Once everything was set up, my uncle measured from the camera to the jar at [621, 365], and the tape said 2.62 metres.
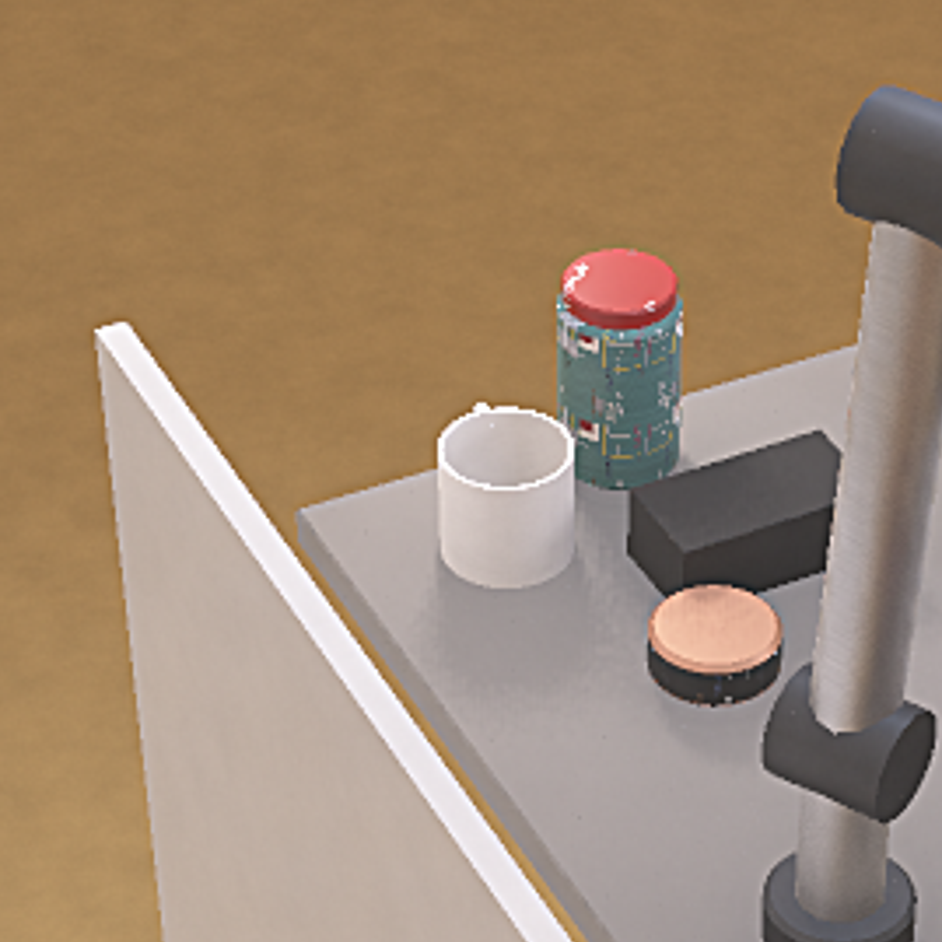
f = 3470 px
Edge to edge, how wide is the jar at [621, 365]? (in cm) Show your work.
Depth = 262.0 cm, as given
Edges: (558, 369), (681, 369)
Apparent size = 681 - 558 = 123 px
Actual size = depth * apparent size / focal length = 262.0 * 123 / 3470 = 9.3 cm
